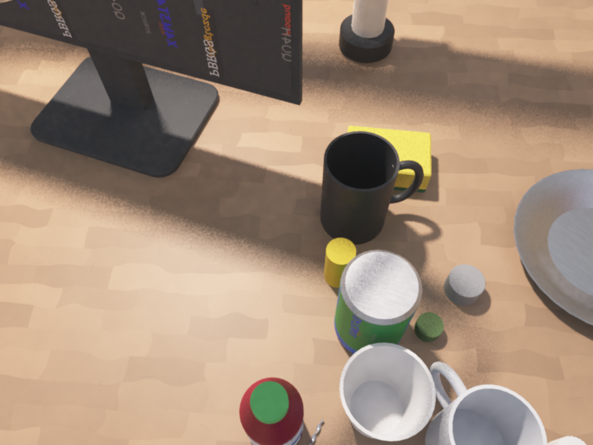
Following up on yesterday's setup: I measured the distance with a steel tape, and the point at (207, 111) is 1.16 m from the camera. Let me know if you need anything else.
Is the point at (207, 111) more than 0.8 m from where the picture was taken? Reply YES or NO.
YES
